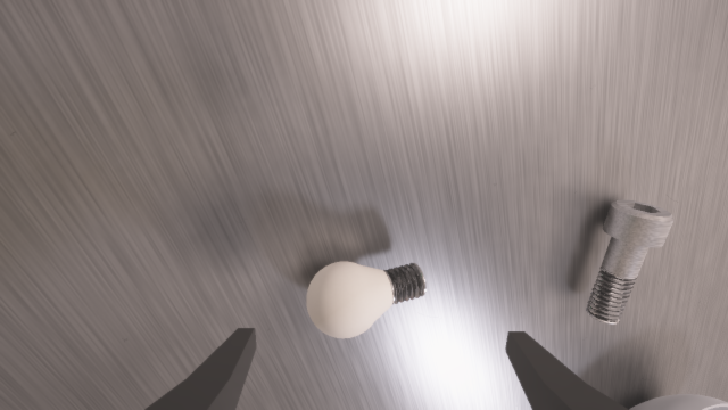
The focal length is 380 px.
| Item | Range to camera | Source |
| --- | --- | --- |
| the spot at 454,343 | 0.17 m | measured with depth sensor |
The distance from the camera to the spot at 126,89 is 0.094 m.
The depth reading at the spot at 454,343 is 0.17 m.
